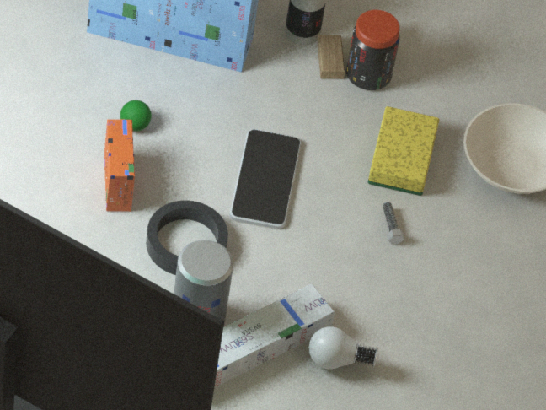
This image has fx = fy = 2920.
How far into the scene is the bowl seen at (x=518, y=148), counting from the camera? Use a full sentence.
In camera coordinates, the bowl seen at (x=518, y=148) has a depth of 3.75 m.
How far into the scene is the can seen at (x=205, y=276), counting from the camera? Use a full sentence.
The camera is separated from the can seen at (x=205, y=276) by 3.43 m.
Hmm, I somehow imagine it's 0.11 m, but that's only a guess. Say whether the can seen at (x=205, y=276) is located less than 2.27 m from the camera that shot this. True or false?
false
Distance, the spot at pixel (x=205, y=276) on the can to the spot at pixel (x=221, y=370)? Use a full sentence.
Measured point to point, the spot at pixel (x=205, y=276) on the can and the spot at pixel (x=221, y=370) are 0.12 m apart.
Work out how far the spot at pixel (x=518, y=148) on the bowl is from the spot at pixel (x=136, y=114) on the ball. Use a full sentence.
The segment joining the spot at pixel (x=518, y=148) on the bowl and the spot at pixel (x=136, y=114) on the ball has a length of 0.49 m.
